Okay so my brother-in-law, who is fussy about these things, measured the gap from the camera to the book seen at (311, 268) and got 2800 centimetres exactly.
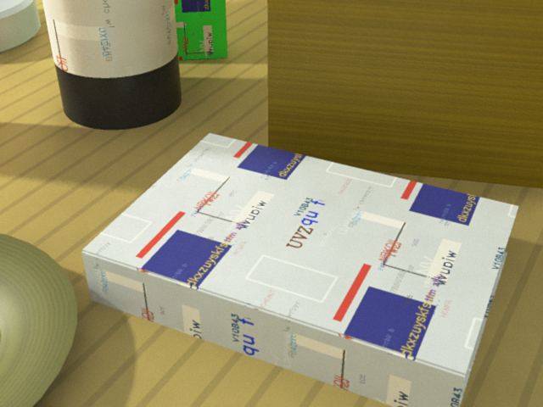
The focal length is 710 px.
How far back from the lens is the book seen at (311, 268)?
About 33 centimetres, going by the photo. Is 2800 centimetres a typo?
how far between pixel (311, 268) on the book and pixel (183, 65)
Approx. 31 centimetres
